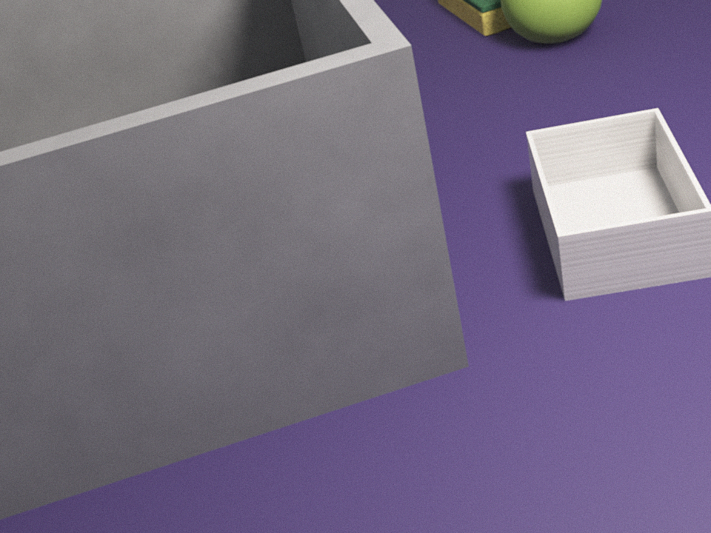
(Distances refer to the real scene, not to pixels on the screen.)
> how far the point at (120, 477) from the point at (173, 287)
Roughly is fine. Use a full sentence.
Measured point to point, the point at (120, 477) and the point at (173, 287) are 4 in apart.
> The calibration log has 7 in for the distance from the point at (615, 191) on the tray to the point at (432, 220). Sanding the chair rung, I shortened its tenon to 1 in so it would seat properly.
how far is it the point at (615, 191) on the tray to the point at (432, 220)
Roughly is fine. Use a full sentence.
The 3D distance between the point at (615, 191) on the tray and the point at (432, 220) comes to 7 in.
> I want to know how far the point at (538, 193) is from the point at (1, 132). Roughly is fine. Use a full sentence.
The vector from the point at (538, 193) to the point at (1, 132) has a length of 12 in.
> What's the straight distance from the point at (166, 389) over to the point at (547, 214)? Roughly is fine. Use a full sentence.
From the point at (166, 389) to the point at (547, 214) it is 8 in.
